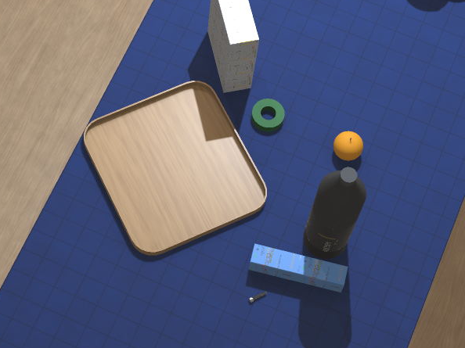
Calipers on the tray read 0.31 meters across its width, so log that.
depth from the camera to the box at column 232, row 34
2.61 meters.
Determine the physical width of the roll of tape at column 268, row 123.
0.07 meters.
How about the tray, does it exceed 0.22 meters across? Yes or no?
Yes.
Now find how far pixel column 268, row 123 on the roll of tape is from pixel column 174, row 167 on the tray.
0.22 meters.
